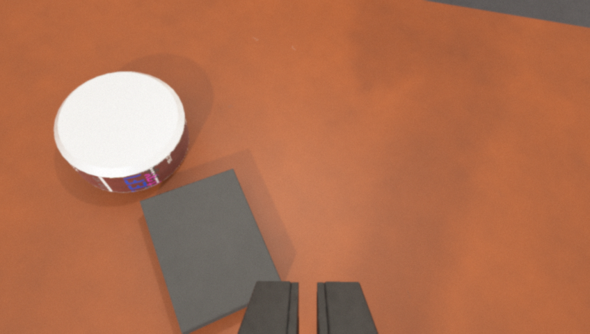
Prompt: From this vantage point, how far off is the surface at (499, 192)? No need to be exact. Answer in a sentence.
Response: In camera coordinates, the surface at (499, 192) has a depth of 32 cm.

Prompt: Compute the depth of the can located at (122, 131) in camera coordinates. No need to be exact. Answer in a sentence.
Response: Seen from the camera, the can located at (122, 131) lies at a depth of 26 cm.

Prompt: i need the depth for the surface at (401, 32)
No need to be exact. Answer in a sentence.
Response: The camera is separated from the surface at (401, 32) by 38 cm.

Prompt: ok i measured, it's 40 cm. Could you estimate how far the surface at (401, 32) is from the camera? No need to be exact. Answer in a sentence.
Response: The surface at (401, 32) sits 40 cm from the camera.

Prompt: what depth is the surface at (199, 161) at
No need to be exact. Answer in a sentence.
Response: The distance from the camera to the surface at (199, 161) is 31 cm.

